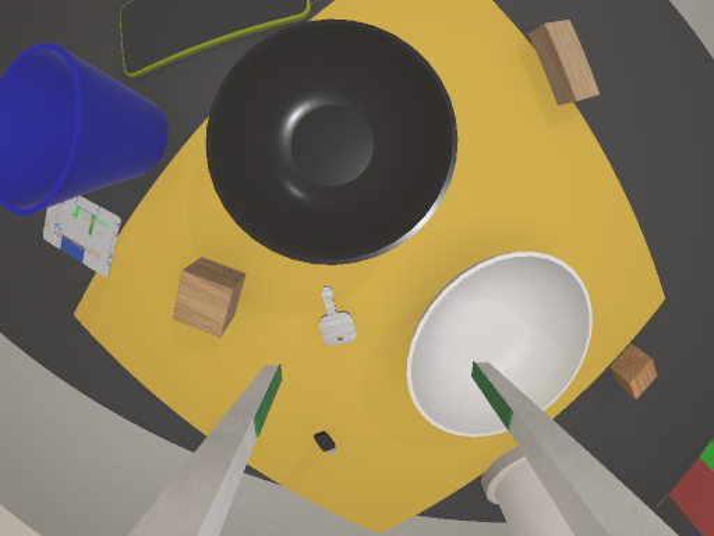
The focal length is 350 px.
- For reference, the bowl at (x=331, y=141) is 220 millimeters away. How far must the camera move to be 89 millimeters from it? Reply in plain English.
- Going by the figure you gave, it's 131 millimeters.
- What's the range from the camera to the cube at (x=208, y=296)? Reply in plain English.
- 210 millimeters from the camera.
